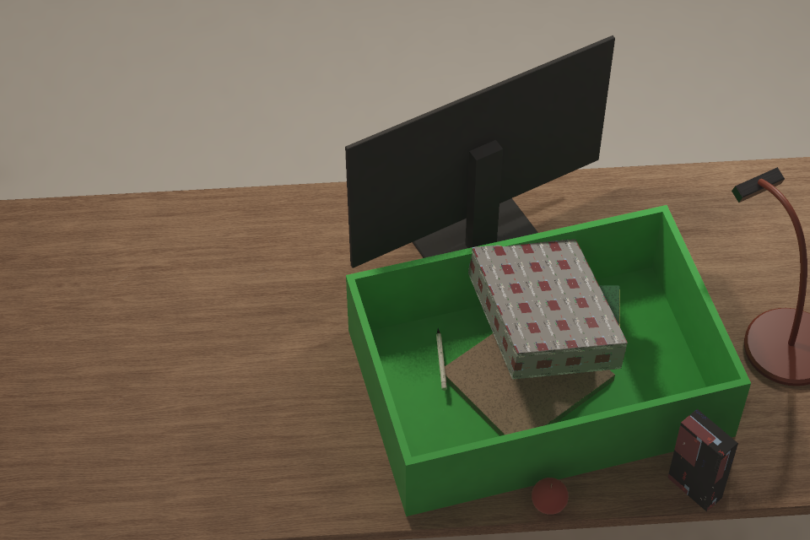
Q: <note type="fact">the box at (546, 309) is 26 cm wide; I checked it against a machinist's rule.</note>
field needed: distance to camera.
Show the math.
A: True span: about 26.0 cm (from the question)
Edge pixels: (492, 330), (598, 286)
Span in pixels = sqrt((598 - 492)^2 + (330 - 286)^2) = 115 px
Focal length: about 1700 px
Depth = focal length * true span / span in pixels = 1700 * 26.0 / 115 = 384.3 cm
